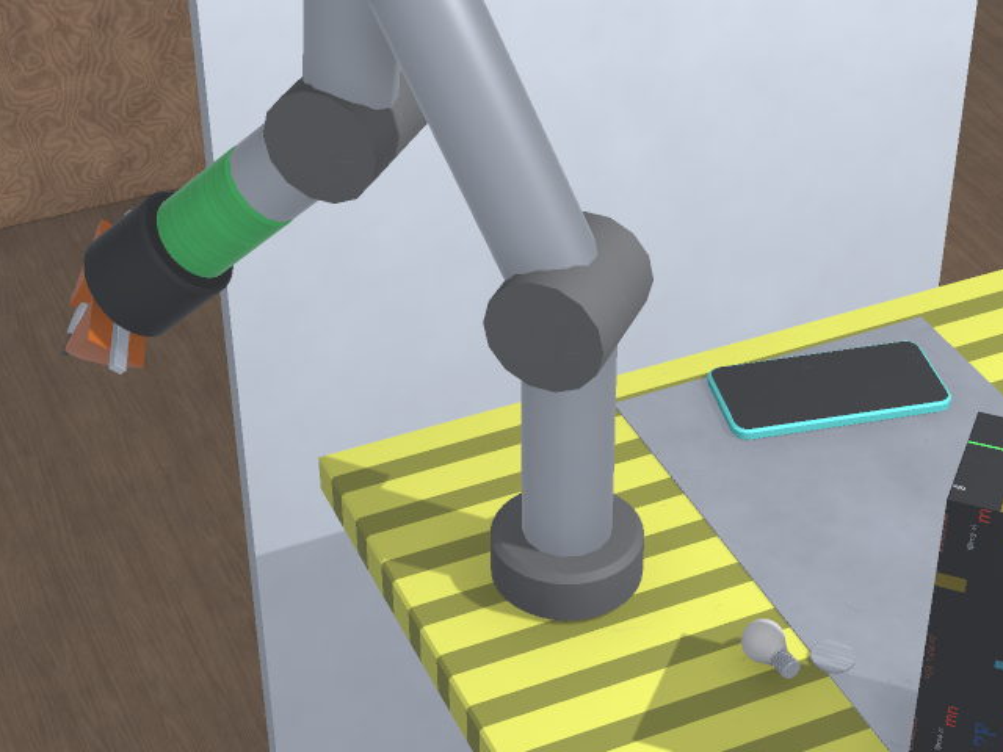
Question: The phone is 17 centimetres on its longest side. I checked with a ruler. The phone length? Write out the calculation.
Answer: Physical span = 17.0 cm, as given
There's nothing to calculate: the length is 17.0 cm.
